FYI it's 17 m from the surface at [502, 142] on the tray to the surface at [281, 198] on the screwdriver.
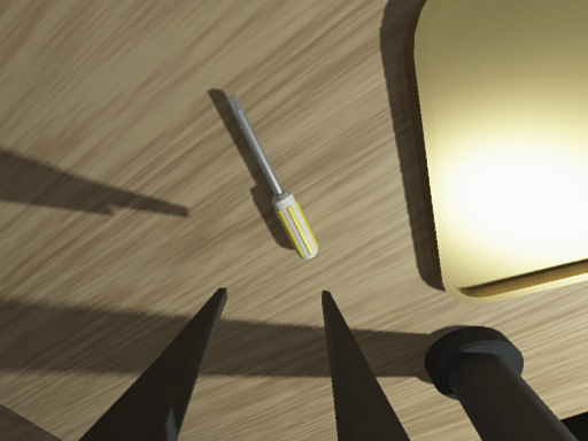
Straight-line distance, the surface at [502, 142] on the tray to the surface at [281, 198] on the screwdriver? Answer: About 16.8 cm, going by the photo. Is 17 m a typo?
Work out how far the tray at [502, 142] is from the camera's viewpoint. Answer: 17.7 cm.
